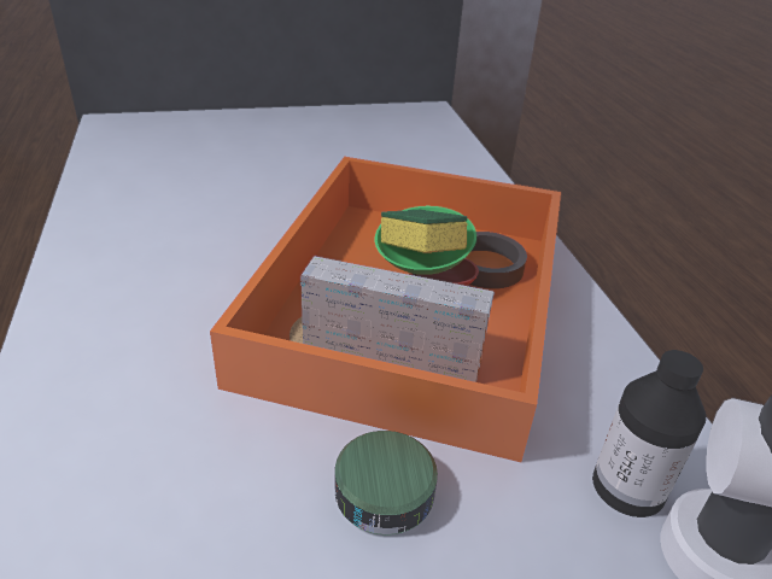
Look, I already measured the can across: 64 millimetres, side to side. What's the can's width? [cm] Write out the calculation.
Actual size ≈ 6.4 cm (your figure)
No estimate is needed, so the answer is 6.4 cm.
